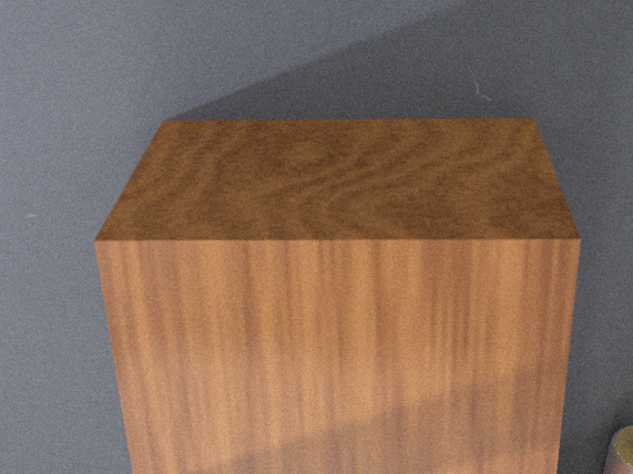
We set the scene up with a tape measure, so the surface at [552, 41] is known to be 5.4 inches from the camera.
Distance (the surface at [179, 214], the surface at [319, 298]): 0.8 inches
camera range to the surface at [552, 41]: 5.4 inches
